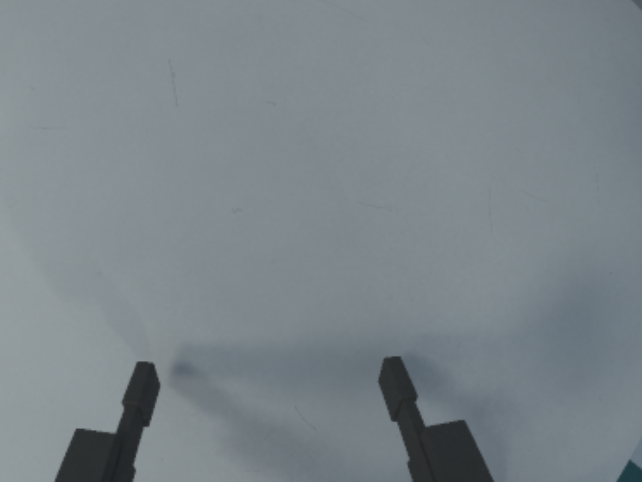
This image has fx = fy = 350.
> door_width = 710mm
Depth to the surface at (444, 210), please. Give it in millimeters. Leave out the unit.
137
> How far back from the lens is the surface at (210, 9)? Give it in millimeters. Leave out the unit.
112
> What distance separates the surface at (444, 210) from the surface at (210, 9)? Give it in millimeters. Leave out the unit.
124
